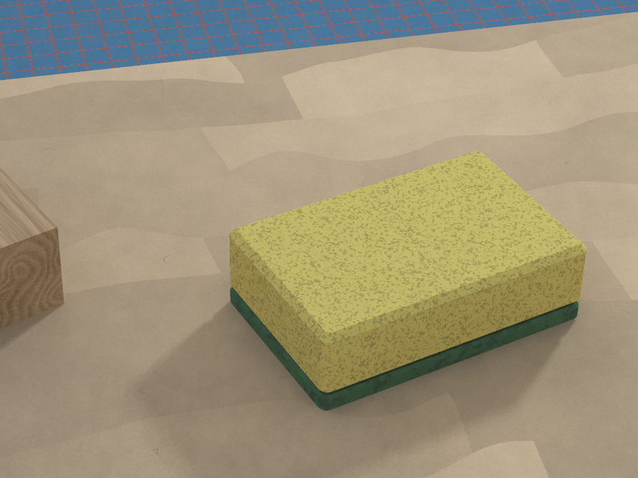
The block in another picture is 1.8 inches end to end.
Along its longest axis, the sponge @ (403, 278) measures 3.8 inches.
